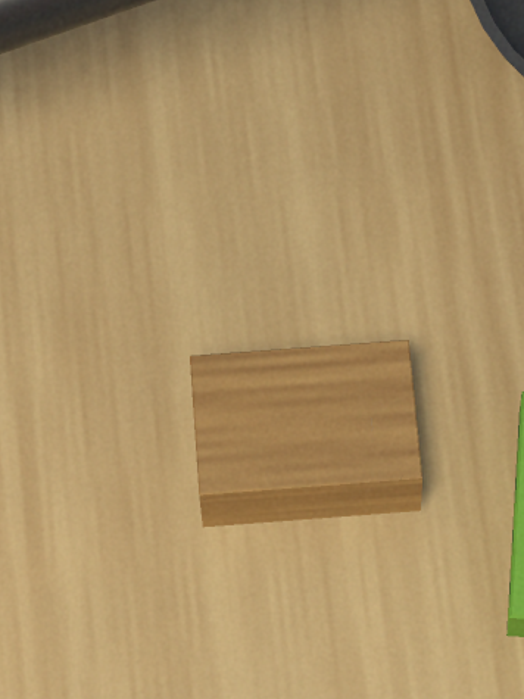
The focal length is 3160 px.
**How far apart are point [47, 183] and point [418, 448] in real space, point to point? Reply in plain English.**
The direct distance between point [47, 183] and point [418, 448] works out to 11.4 centimeters.

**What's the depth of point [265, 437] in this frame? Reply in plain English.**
The distance from the camera to point [265, 437] is 68.1 centimeters.

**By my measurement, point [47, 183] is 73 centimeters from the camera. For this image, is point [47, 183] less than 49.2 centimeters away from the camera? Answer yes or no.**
No.

